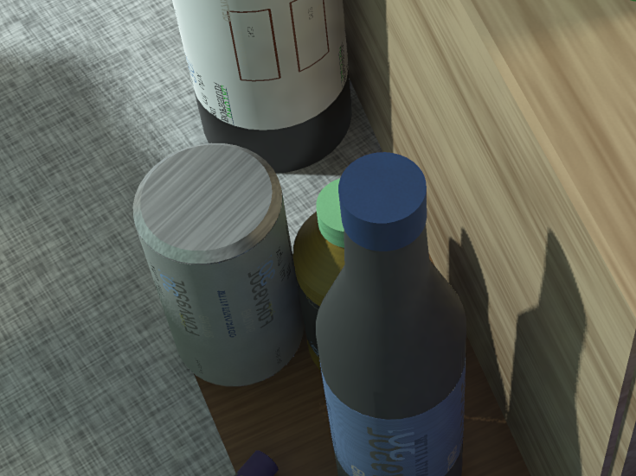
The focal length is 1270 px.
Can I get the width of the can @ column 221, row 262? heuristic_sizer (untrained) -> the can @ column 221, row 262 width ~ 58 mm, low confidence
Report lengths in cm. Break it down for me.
Depth: about 57.9 cm
Opposite edges: (155, 287), (290, 242)
Apparent size = sqrt((290 - 155)^2 + (287 - 242)^2) = 142 px
Actual size = depth * apparent size / focal length = 57.9 * 142 / 1270 = 6.5 cm
